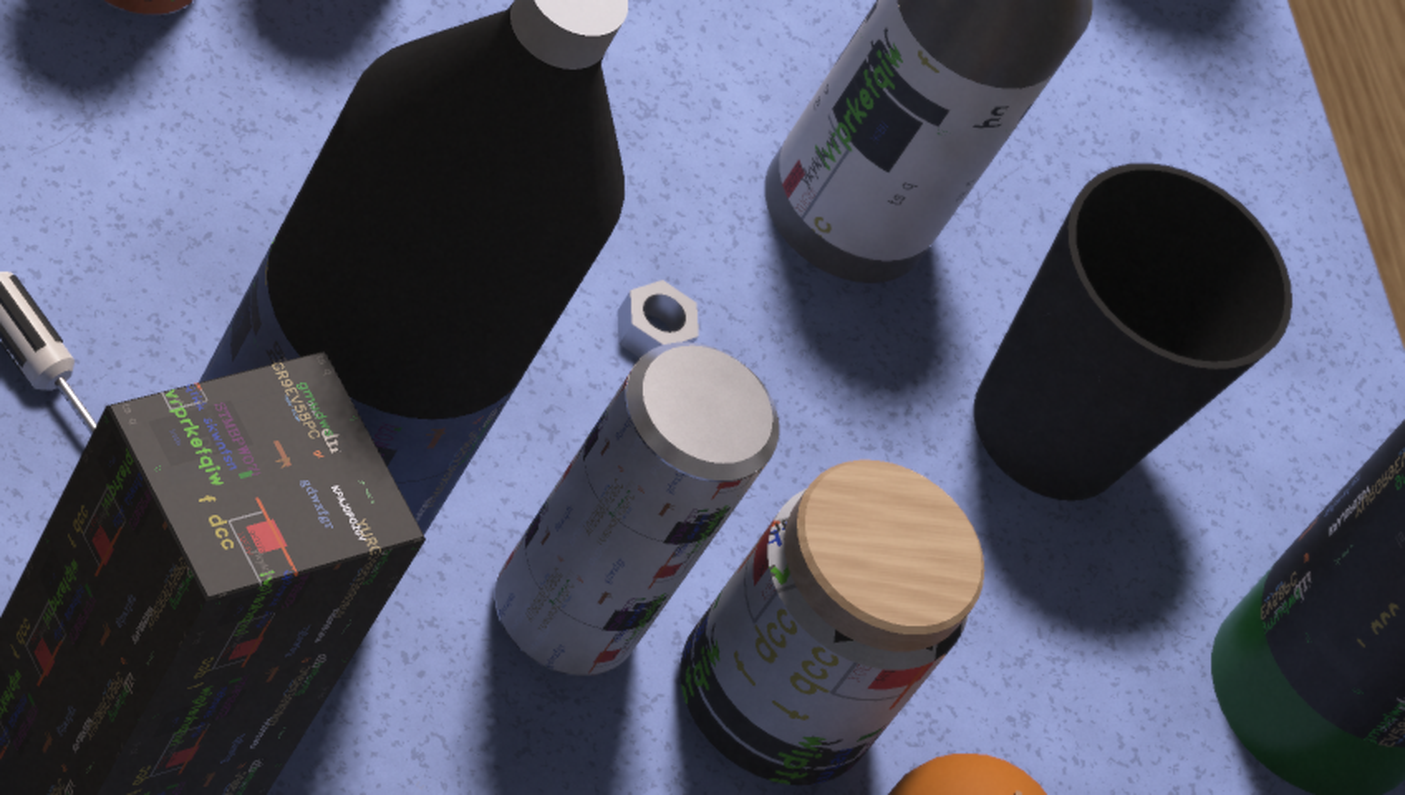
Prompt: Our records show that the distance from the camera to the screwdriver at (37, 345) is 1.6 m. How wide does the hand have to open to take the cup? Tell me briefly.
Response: The width of the cup is 0.08 m.

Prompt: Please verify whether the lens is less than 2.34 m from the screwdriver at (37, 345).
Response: Yep

